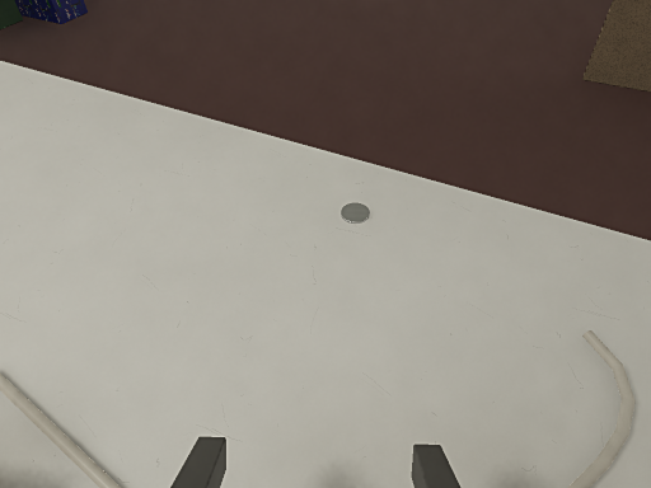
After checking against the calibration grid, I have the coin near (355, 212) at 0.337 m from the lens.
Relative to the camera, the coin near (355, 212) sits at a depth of 0.337 m.
